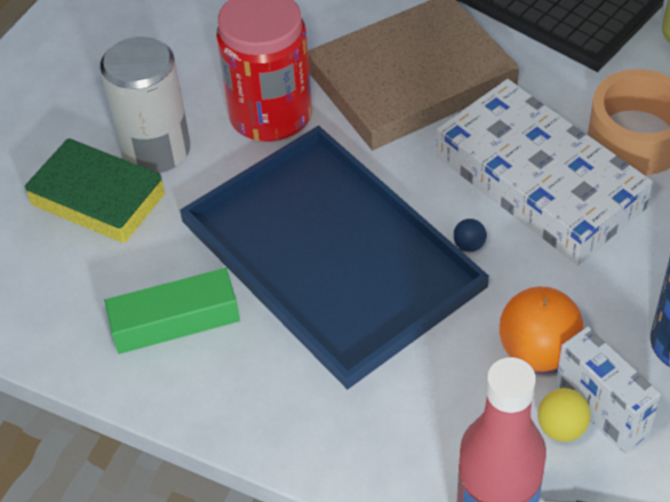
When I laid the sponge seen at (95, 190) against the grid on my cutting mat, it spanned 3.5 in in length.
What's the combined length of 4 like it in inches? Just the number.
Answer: 14
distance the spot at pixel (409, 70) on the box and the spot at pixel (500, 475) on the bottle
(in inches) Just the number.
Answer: 16.7
